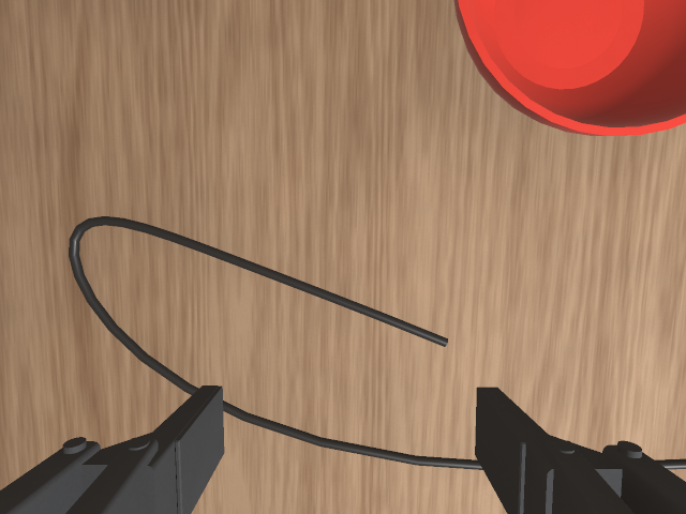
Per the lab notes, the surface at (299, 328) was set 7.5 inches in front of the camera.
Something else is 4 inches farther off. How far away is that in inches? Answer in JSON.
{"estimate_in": 11.5}
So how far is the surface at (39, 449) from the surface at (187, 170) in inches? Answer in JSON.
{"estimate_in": 6.5}
